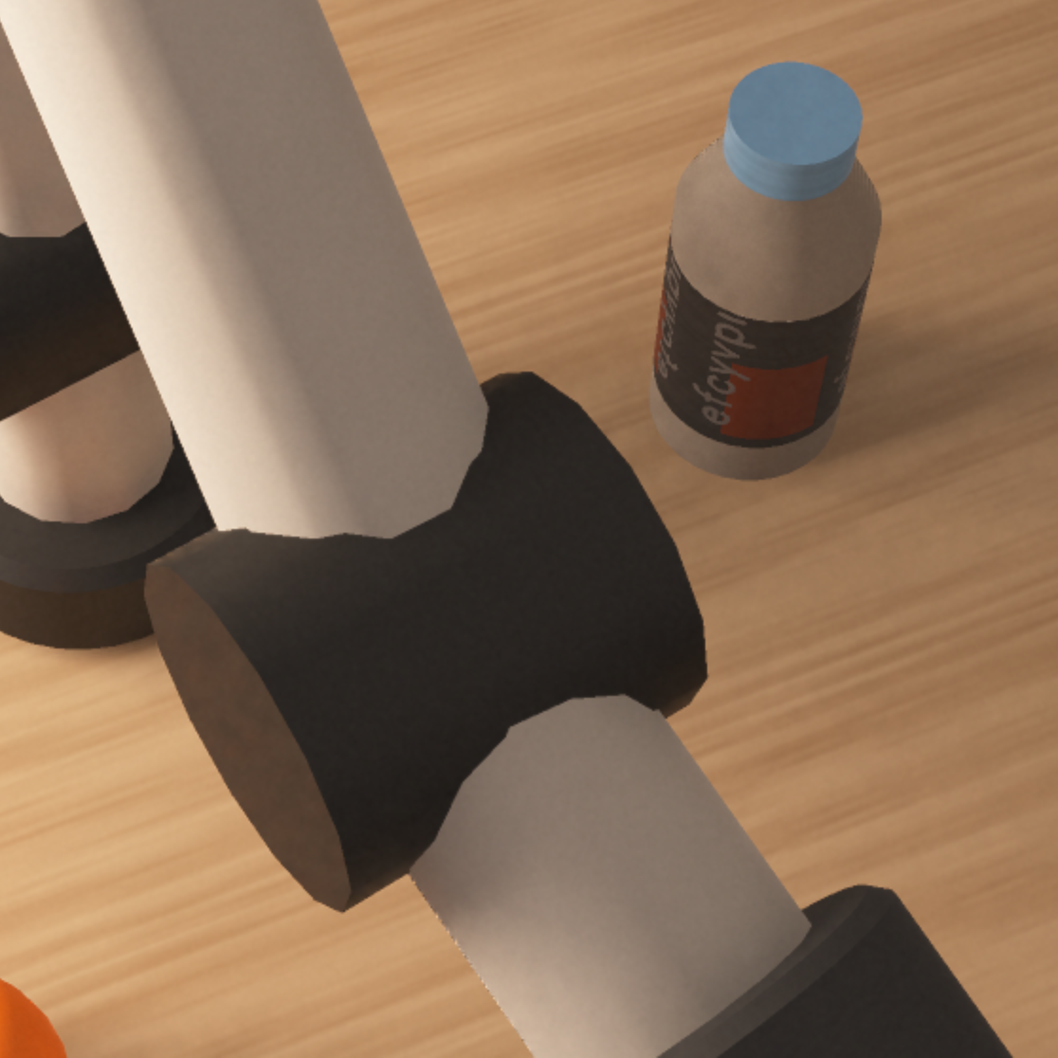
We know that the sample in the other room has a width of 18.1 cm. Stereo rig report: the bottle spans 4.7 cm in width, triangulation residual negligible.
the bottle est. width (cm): 4.7
